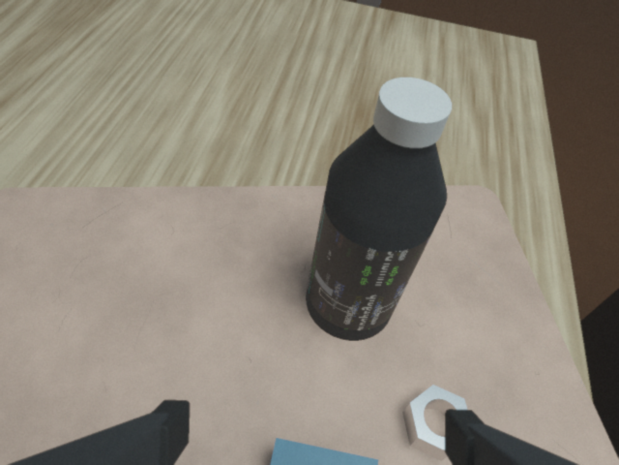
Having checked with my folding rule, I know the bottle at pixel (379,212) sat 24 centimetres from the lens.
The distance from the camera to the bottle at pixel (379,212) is 24 centimetres.
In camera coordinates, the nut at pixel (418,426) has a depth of 29 centimetres.
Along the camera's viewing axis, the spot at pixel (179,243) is 38 centimetres out.
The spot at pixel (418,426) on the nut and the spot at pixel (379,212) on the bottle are 14 centimetres apart.
